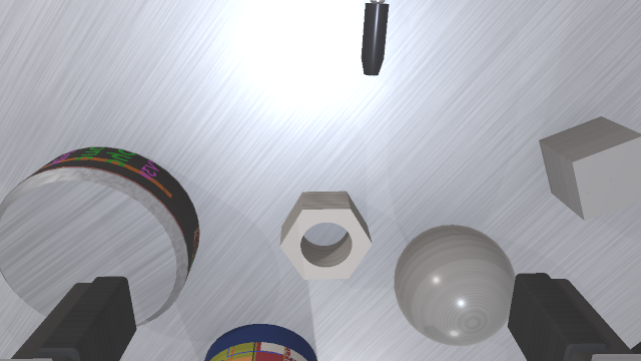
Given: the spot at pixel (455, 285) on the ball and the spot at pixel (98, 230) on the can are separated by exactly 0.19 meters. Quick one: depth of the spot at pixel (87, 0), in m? ~0.244 meters
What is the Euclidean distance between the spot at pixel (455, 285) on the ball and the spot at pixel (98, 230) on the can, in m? 0.19 meters
